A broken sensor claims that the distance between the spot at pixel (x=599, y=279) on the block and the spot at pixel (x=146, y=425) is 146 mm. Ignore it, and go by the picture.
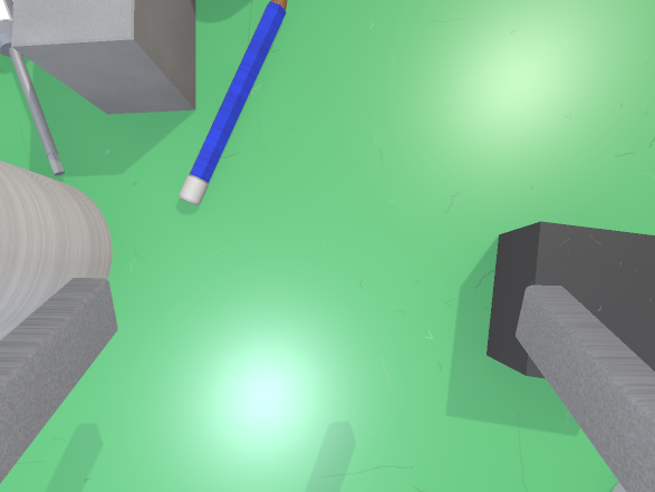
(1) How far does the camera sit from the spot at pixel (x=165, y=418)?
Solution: roughly 203 mm
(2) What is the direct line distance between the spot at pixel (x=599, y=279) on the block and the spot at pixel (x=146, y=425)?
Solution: roughly 201 mm
